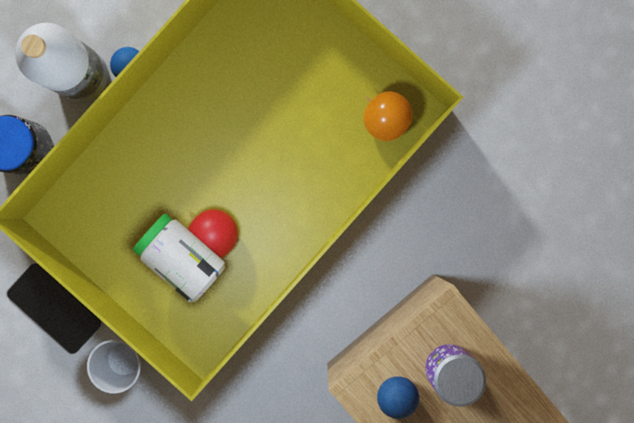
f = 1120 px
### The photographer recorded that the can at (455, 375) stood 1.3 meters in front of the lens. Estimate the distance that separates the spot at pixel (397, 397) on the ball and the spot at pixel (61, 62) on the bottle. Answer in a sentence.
I get 0.6 meters.

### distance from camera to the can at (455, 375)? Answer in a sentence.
The depth is 1.3 meters.

